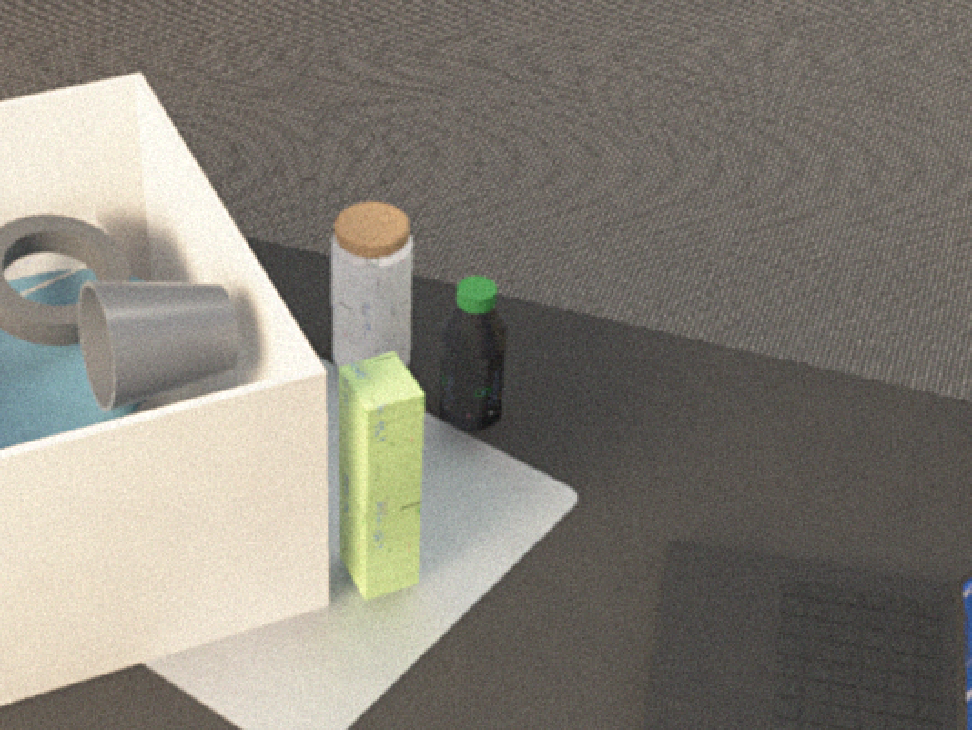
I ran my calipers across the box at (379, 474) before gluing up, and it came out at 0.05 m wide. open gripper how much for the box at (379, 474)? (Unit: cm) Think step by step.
Physical span ≈ 5.0 cm (from the question)
No estimate is needed, so the answer is 5.0 cm.
